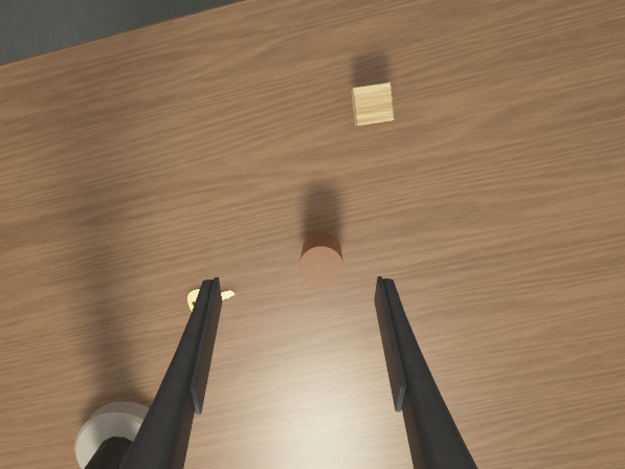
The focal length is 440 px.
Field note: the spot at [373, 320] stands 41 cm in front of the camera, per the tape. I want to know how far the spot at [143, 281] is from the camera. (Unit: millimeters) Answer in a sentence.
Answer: The distance from the camera to the spot at [143, 281] is 407 mm.
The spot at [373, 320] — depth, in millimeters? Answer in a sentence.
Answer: The spot at [373, 320] has a depth from the camera of 410 mm.
